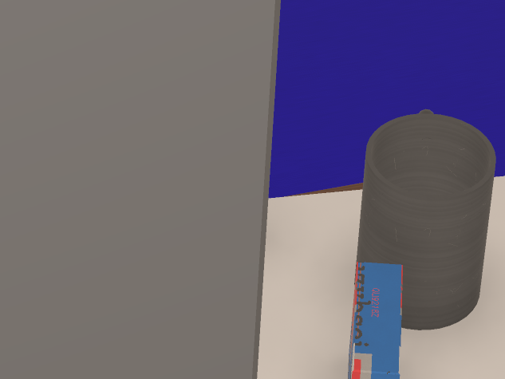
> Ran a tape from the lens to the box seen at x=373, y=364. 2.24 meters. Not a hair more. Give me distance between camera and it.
2.24 meters
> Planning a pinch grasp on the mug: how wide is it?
0.09 meters
